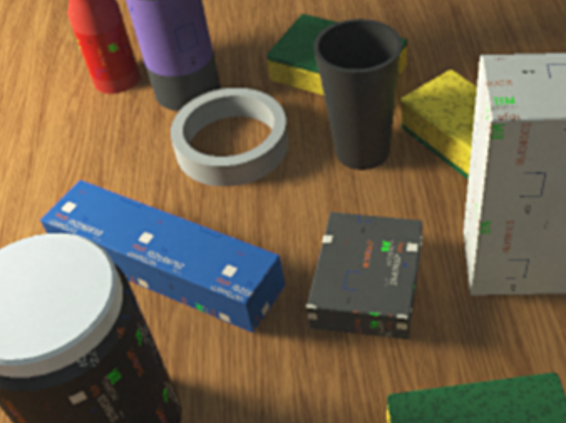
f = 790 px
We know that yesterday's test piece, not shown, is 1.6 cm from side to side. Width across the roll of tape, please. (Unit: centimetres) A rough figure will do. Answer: 9
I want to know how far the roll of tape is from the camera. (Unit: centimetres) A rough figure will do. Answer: 69
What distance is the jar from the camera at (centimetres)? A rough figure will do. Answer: 38
